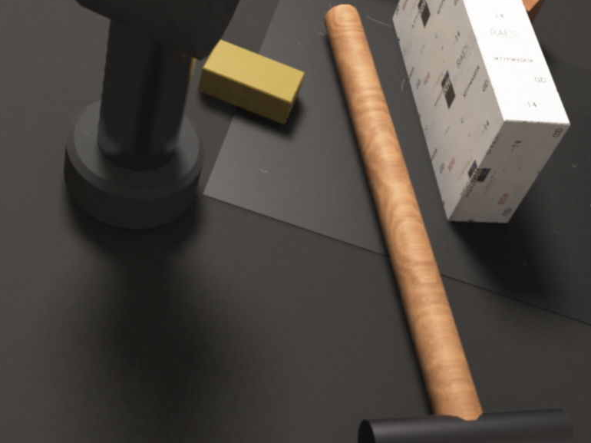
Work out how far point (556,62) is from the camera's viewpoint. 76.2 cm
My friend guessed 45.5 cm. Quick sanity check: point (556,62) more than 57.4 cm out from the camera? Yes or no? Yes
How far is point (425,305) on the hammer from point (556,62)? 28.5 cm
